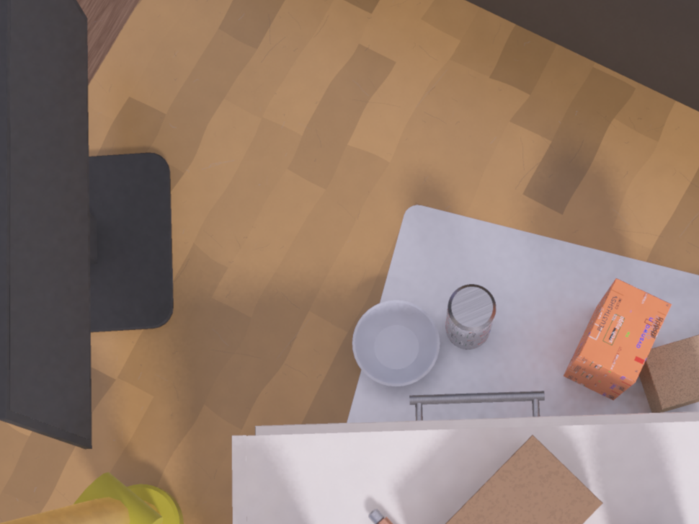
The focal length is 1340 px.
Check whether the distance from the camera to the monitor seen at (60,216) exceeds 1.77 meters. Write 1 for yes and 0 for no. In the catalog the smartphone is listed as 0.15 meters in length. 0
